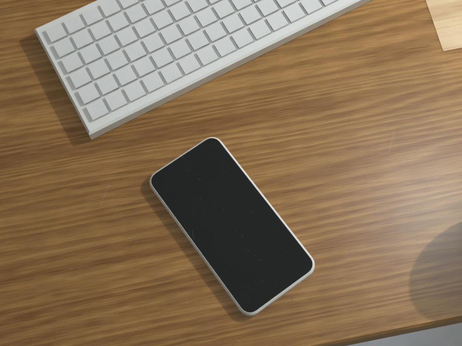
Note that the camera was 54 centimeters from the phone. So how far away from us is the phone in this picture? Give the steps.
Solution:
Distance from the camera = 54.0 cm (as stated)
No estimate is needed, so the answer is 54.0 cm.
